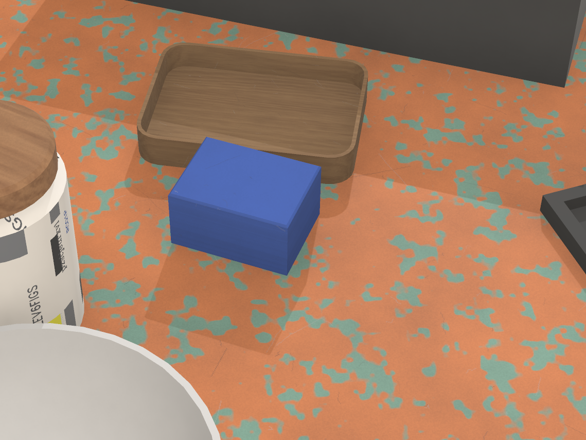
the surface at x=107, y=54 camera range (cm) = 77.2
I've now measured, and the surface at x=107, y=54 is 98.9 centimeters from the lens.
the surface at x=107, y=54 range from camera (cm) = 98.9
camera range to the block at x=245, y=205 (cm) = 81.8
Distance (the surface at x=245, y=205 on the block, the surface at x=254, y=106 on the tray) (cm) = 14.2
